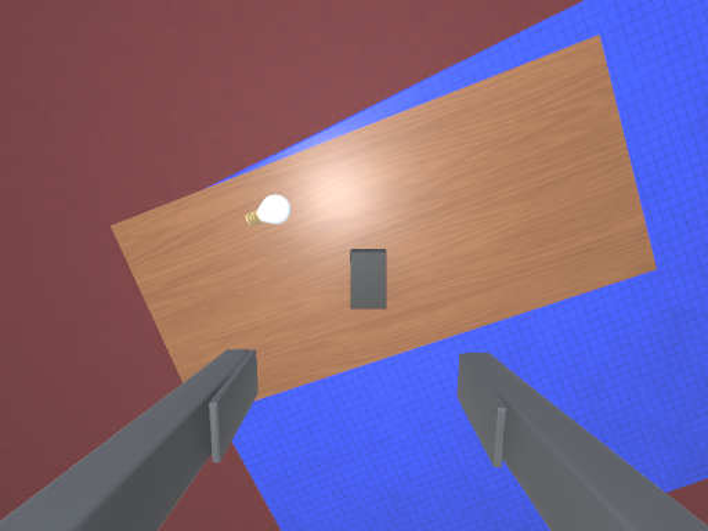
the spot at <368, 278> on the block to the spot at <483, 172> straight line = 6.7 inches
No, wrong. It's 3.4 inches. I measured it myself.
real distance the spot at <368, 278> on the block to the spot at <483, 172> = 3.4 inches
